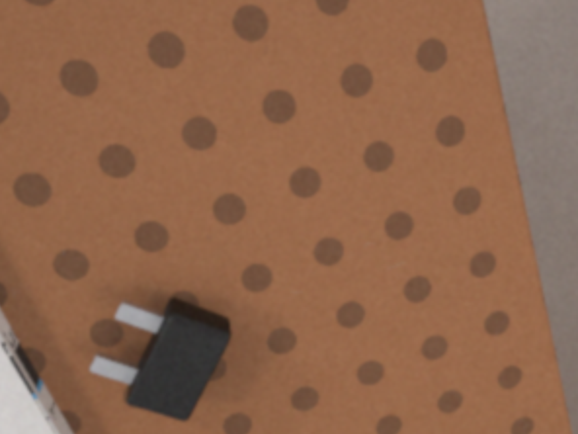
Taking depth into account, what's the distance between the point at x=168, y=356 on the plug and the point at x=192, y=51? About 10.3 cm
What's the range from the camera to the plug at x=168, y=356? About 25 cm
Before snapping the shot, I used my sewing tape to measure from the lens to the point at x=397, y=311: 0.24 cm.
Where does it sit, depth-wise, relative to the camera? 0.24 cm can't be right. It looks like about 27.7 cm.
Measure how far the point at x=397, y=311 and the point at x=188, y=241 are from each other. About 8.6 cm
